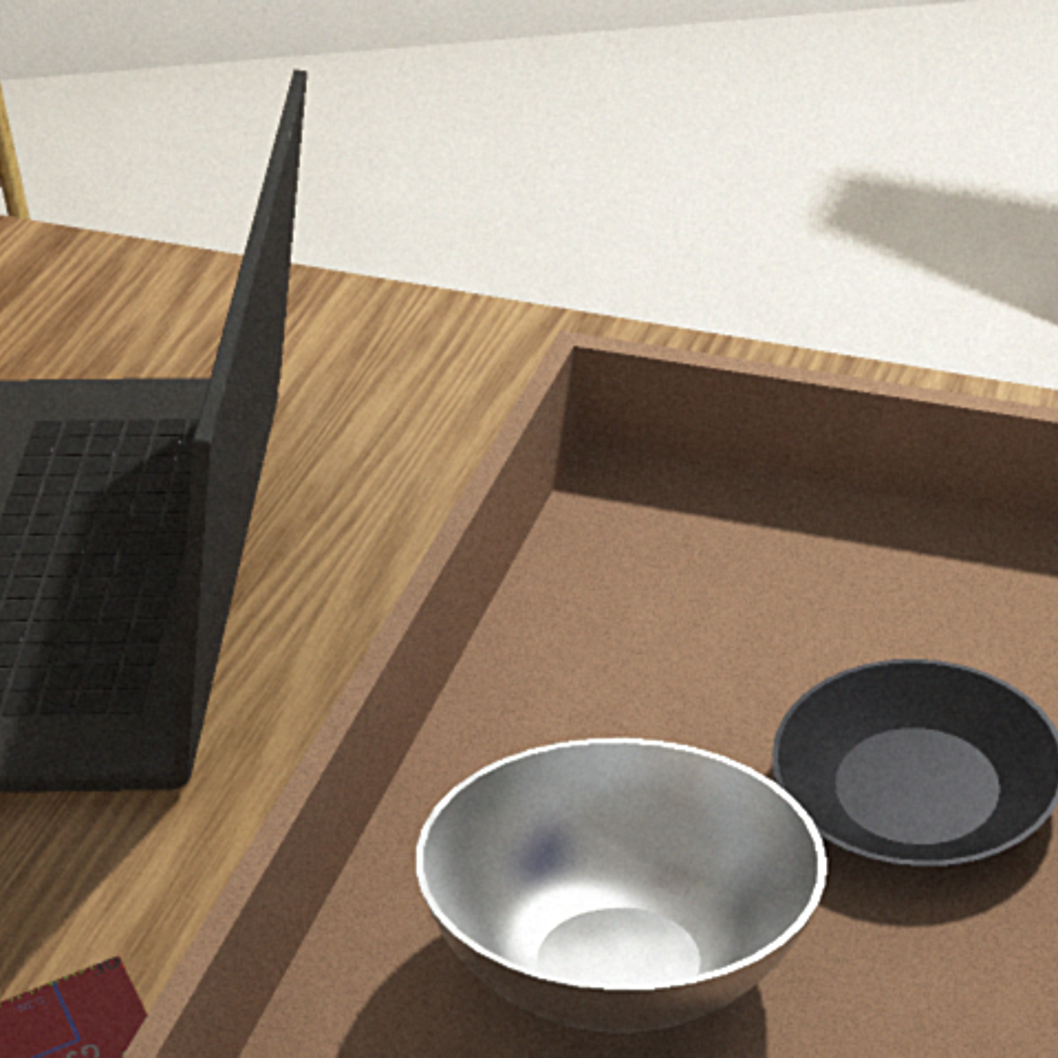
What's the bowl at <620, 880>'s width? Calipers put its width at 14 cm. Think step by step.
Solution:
Physical size = 14.0 cm (your figure)
There's nothing to calculate: the width is 14.0 cm.
